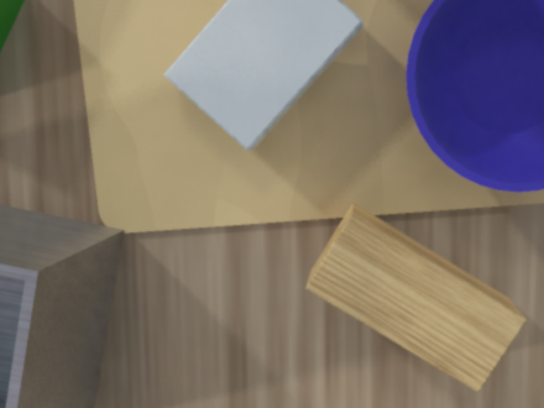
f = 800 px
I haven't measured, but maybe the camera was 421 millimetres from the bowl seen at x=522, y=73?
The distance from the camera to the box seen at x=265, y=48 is 286 millimetres.
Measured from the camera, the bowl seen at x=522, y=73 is 293 millimetres away.
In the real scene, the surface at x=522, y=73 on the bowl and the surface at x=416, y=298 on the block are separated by 94 millimetres, point to point.
